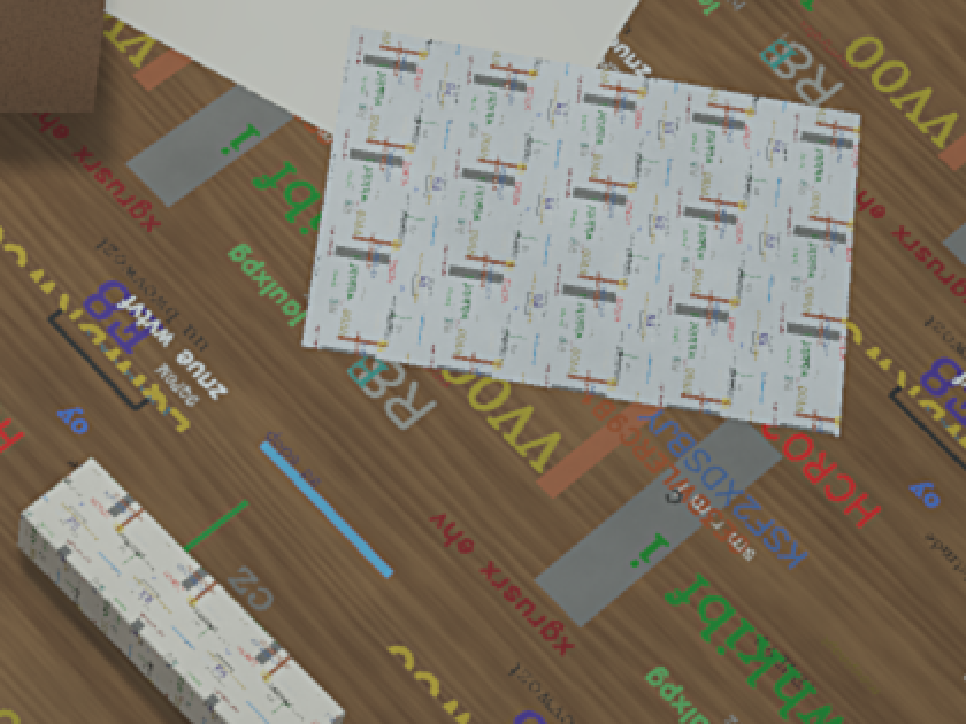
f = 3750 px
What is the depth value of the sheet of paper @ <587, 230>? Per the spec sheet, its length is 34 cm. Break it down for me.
Real size ~ 34.0 cm (given)
Edge pixels: (326, 185), (848, 273)
Size in the image = sqrt((848 - 326)**2 + (273 - 185)**2) = 529 px
Distance = focal length * real size / size in the image = 3750 * 34.0 / 529 = 241.0 cm
